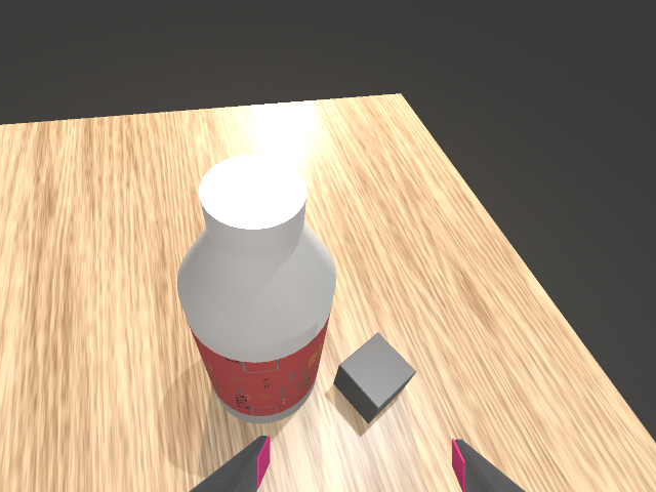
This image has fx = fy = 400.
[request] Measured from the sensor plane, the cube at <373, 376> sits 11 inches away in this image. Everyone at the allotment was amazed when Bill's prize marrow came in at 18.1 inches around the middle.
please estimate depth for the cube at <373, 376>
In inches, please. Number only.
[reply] 11
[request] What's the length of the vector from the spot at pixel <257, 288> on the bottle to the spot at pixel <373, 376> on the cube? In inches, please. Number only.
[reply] 5.7
